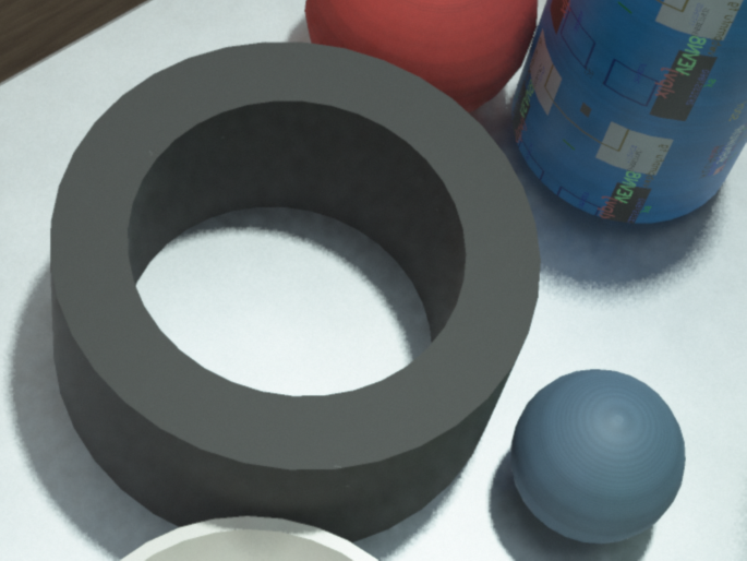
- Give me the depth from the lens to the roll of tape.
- 45 centimetres.
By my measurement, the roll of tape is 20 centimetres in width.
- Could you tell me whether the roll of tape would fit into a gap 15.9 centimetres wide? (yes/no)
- No.
